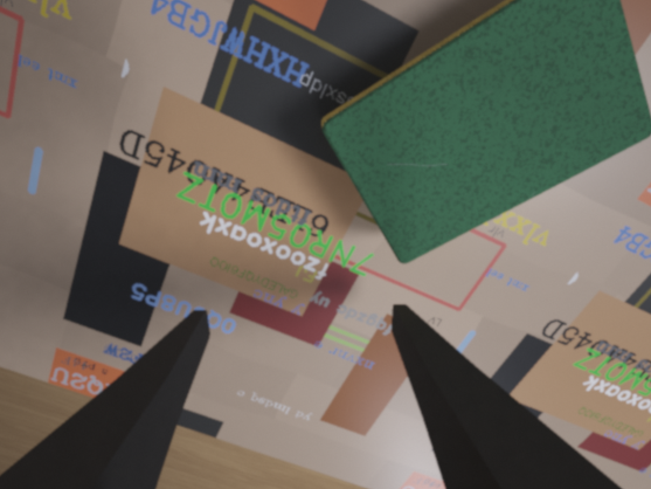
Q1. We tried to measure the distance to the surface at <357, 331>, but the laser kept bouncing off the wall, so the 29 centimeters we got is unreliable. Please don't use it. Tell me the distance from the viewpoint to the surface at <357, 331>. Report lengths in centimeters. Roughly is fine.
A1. Approximately 23 centimeters

